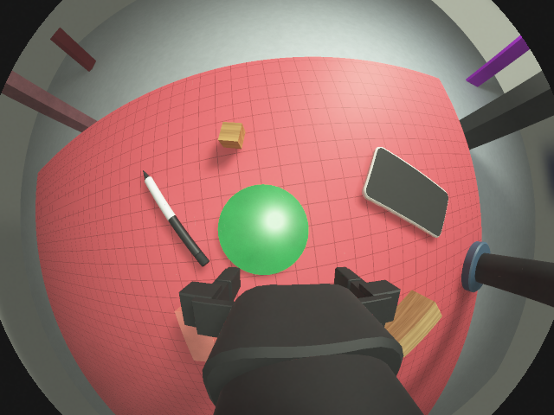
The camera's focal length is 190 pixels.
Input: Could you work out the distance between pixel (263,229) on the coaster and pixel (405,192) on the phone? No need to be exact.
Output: about 17 cm
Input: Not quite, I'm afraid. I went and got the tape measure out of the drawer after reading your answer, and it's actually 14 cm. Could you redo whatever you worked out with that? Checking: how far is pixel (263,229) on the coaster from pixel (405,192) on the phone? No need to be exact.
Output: 14 cm
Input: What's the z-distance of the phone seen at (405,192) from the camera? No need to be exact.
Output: about 15 cm
